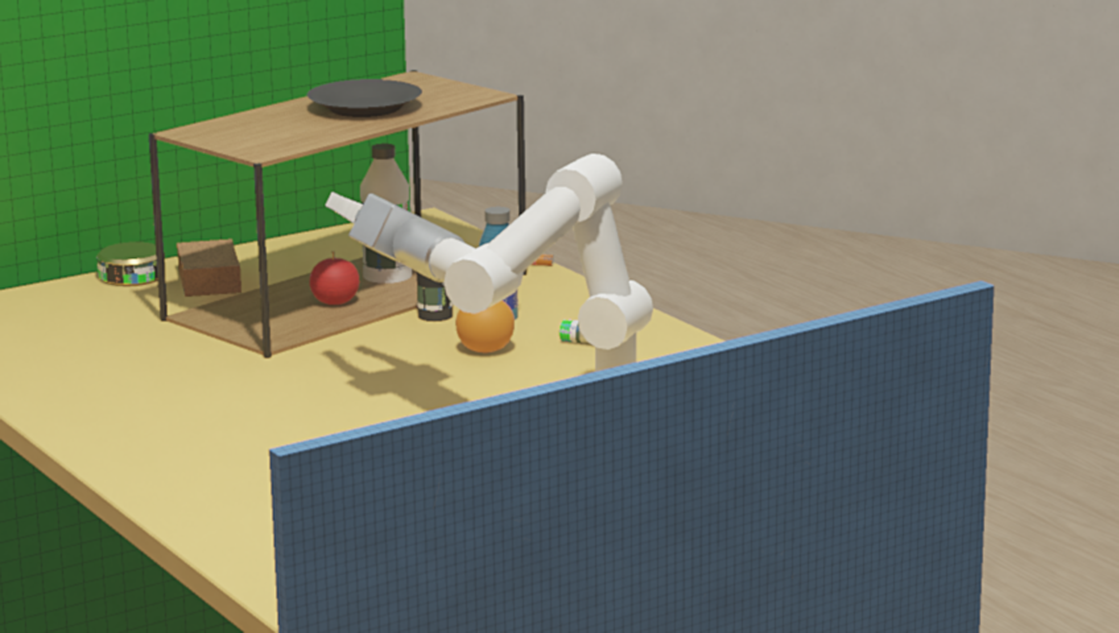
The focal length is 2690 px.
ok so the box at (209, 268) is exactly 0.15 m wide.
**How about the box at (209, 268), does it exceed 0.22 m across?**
no

